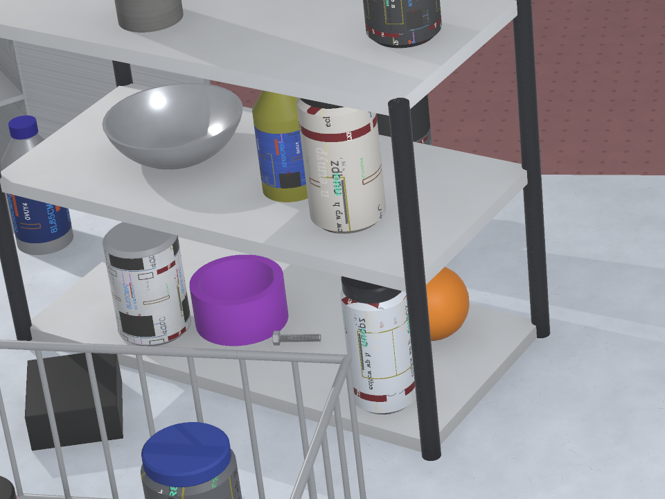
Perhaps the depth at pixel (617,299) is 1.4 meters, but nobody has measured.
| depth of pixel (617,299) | 2.15 meters |
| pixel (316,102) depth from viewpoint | 1.88 meters |
